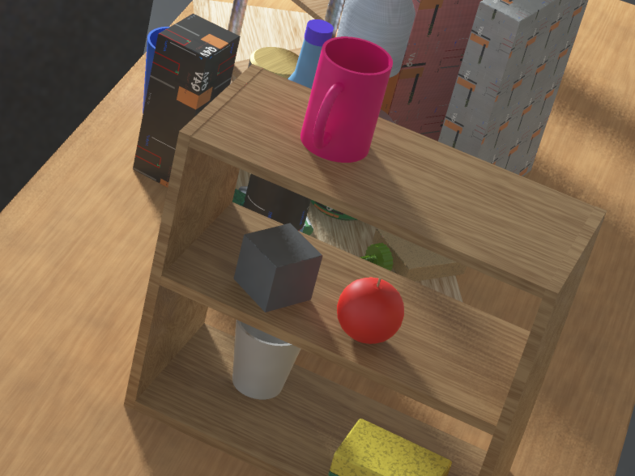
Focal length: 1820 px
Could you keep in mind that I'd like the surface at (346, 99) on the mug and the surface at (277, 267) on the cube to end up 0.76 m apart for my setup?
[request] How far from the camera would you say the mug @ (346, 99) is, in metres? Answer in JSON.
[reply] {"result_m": 1.68}
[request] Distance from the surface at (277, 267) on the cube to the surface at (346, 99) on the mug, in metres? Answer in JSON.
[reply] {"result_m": 0.18}
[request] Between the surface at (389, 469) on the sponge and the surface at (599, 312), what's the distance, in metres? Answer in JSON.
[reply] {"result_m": 0.48}
